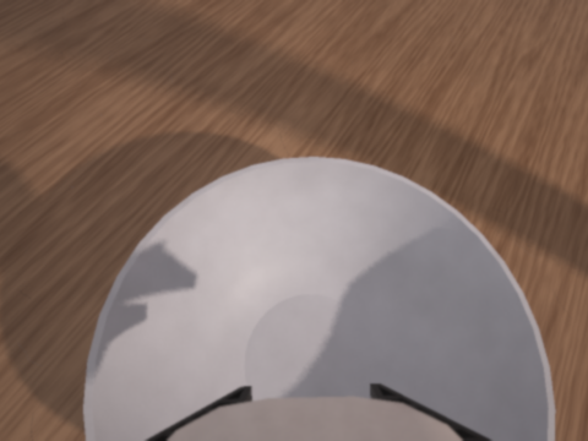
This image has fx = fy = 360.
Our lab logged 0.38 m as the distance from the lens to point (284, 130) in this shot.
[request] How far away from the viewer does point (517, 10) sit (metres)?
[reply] 0.526 m
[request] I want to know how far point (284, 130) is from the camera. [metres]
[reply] 0.38 m
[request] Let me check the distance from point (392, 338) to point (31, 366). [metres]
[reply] 0.263 m
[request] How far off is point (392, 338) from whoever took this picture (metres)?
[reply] 0.283 m
